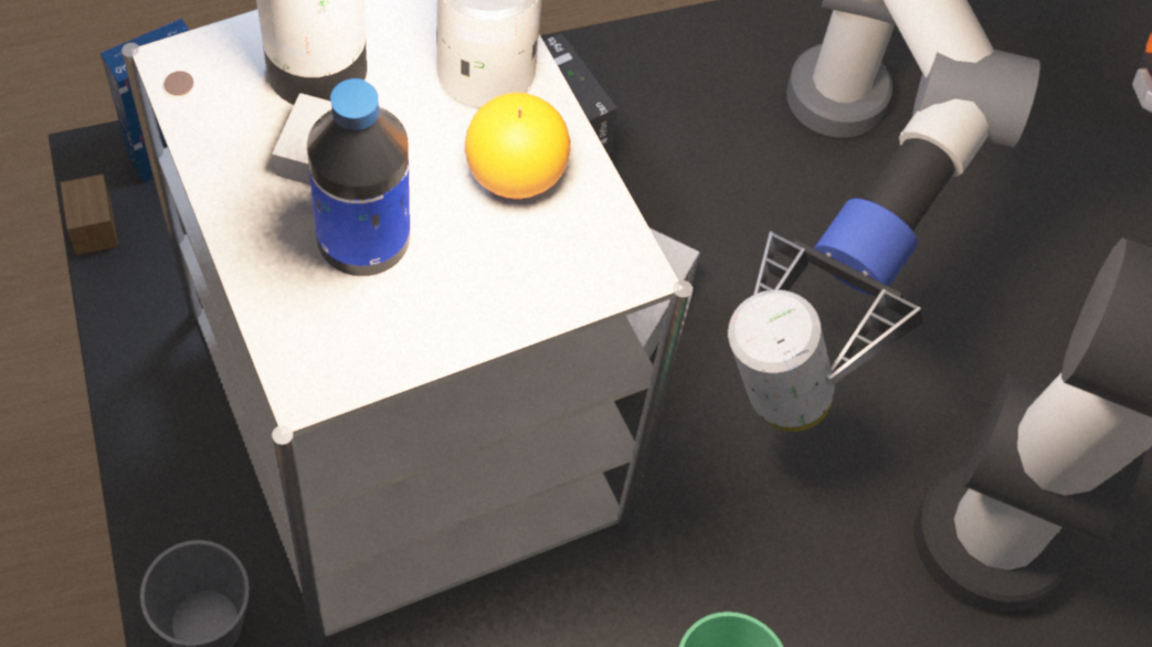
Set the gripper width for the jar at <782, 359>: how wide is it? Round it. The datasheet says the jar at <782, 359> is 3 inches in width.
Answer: 3 inches
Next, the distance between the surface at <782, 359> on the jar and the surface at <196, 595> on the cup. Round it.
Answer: ~25 inches
